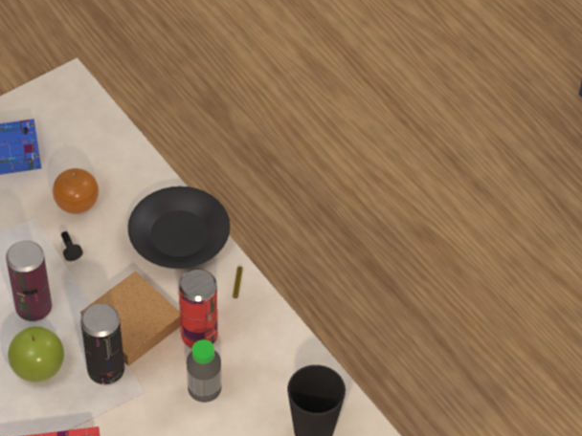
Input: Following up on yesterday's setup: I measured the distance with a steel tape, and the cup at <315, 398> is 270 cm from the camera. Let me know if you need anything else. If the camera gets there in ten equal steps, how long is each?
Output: 27 cm
